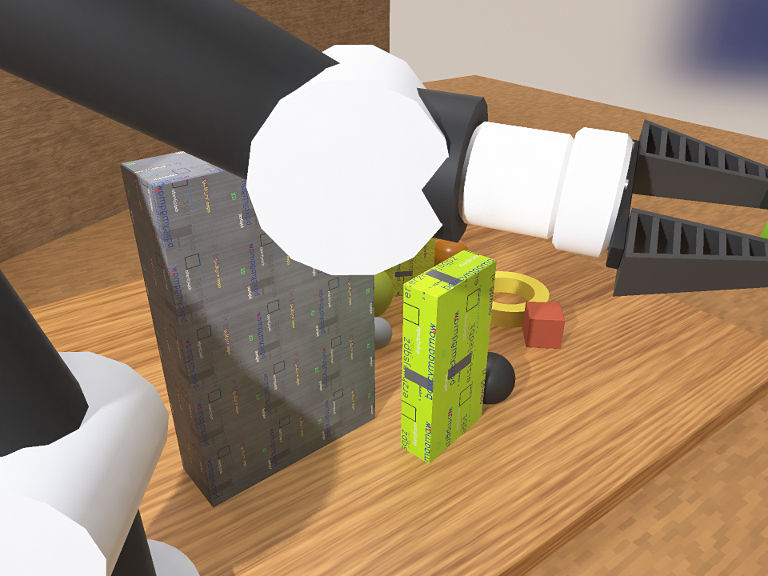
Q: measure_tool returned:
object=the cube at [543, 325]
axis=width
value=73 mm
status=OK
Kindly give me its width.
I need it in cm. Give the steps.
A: Real size = 7.3 cm (given)
Answer: 7.3 cm
